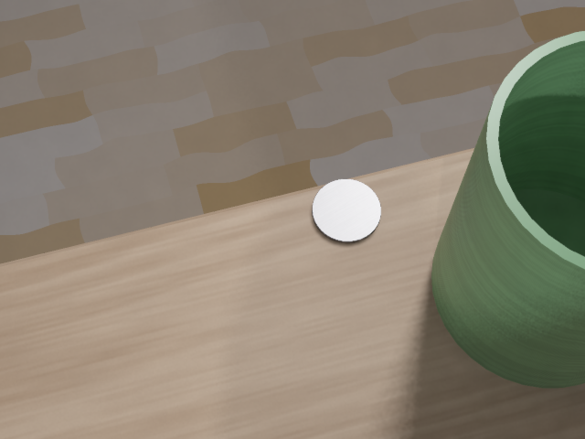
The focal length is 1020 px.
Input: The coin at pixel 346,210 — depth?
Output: 35.7 cm
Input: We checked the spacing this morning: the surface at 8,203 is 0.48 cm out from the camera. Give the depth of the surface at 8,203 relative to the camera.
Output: I think there's been a mix-up: it looks like 132.9 cm, not 0.48 cm.
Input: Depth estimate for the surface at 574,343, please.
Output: 29.1 cm
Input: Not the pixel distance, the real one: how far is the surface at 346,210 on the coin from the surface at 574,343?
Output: 9.7 cm
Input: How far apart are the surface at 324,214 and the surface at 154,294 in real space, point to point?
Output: 6.5 cm
